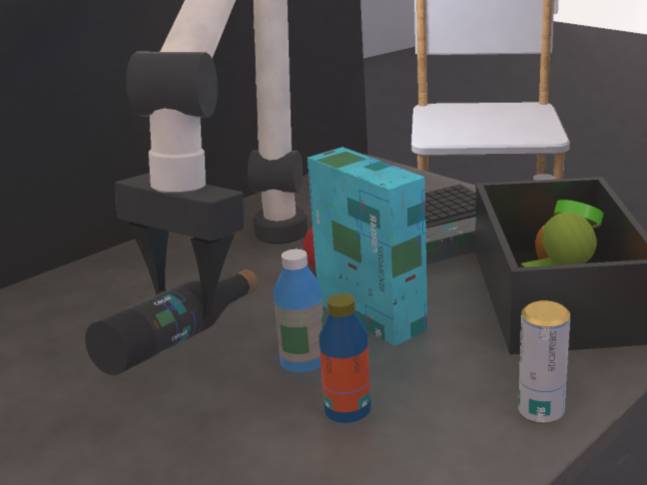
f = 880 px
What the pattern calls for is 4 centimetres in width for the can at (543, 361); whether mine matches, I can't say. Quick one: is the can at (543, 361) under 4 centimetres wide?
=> No.
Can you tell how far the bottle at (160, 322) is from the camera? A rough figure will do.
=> 94 centimetres.
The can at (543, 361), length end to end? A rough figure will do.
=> 14 centimetres.
